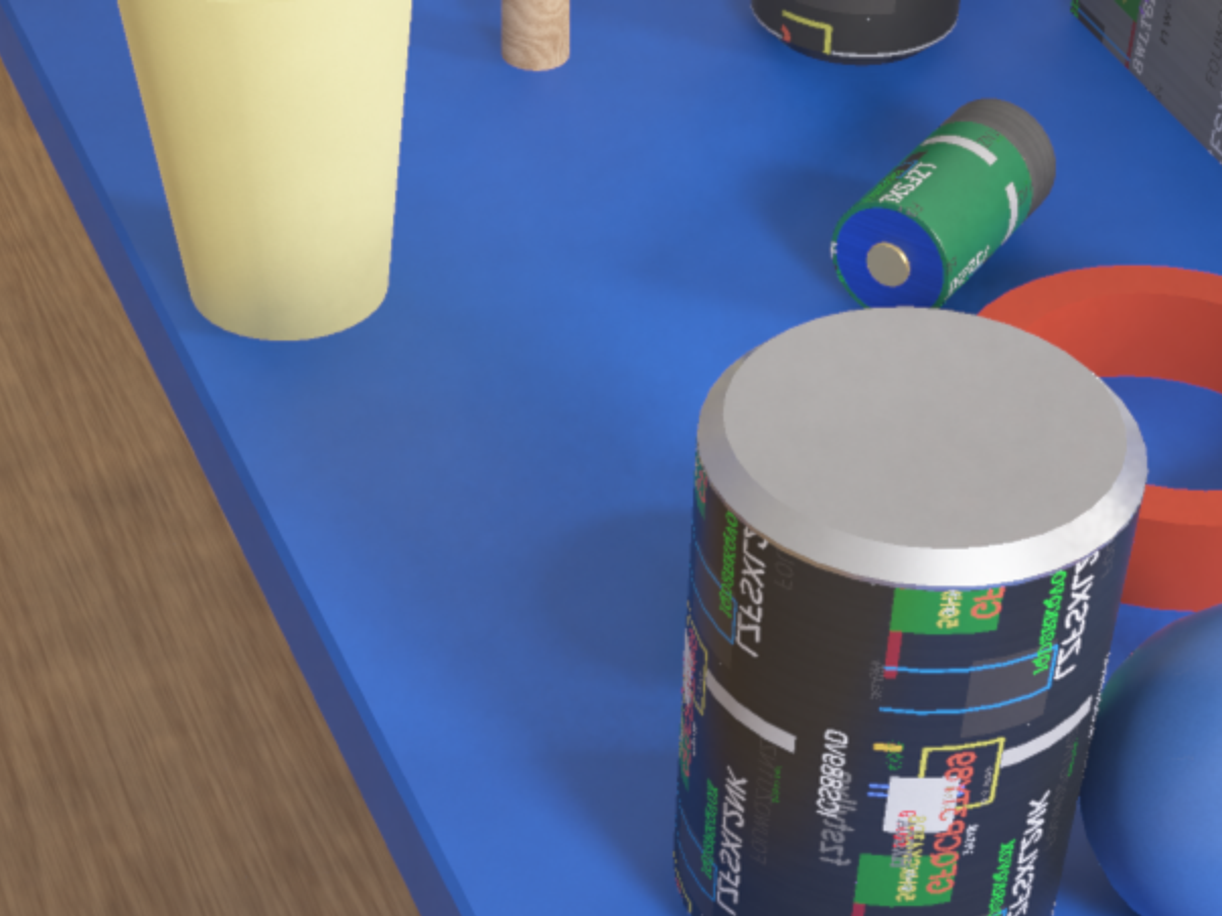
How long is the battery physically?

7cm.

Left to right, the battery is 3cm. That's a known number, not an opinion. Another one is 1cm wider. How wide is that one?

4cm.

